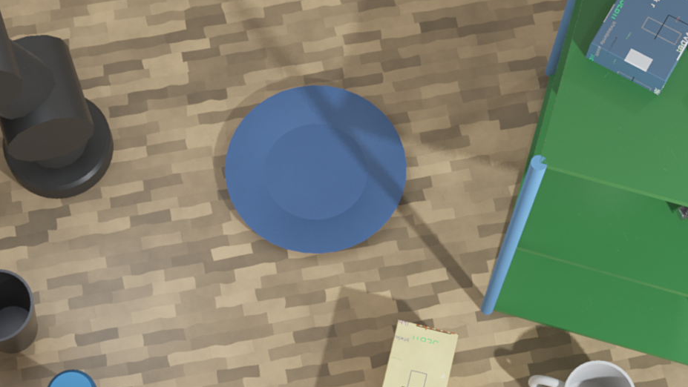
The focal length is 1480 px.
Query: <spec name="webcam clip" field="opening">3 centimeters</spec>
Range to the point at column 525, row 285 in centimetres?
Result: 170 centimeters
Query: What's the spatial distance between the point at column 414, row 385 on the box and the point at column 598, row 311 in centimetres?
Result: 25 centimeters
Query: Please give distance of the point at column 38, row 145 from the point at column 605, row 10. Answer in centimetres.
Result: 64 centimeters
